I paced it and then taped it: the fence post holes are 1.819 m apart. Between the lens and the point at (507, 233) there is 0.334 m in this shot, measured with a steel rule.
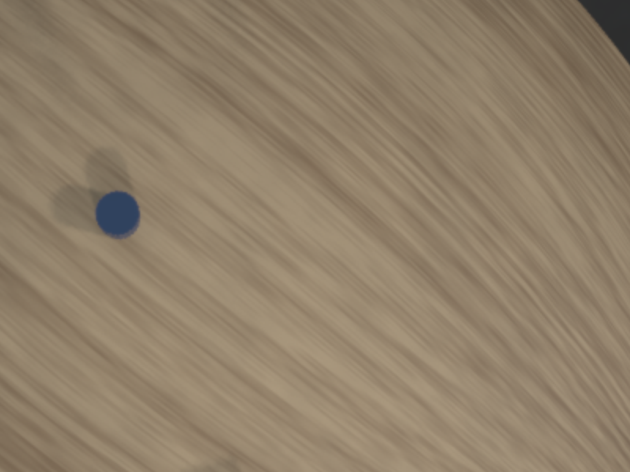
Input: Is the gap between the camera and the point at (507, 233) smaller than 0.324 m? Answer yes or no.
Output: no
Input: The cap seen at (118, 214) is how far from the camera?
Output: 0.237 m
